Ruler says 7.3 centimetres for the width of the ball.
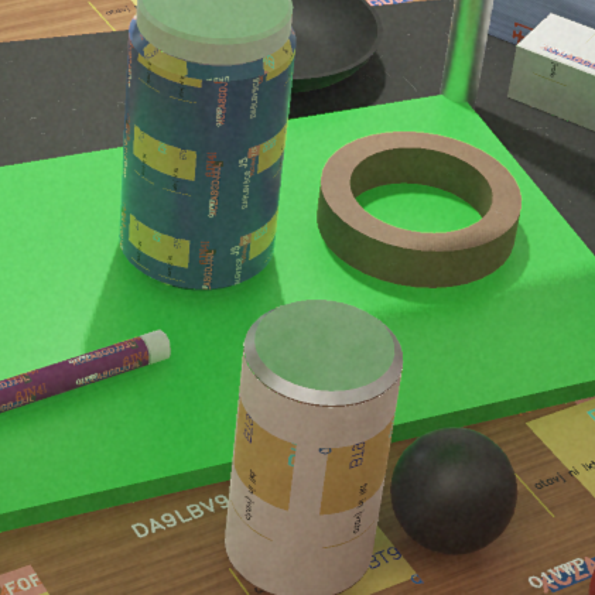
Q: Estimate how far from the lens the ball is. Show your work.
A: Physical size = 7.3 cm (your figure)
Edge pixels: (390, 491), (516, 491)
Apparent size = 516 - 390 = 126 px
Focal length ≈ 2050 px
Distance = focal length * physical size / apparent size = 2050 * 7.3 / 126 = 118.8 cm
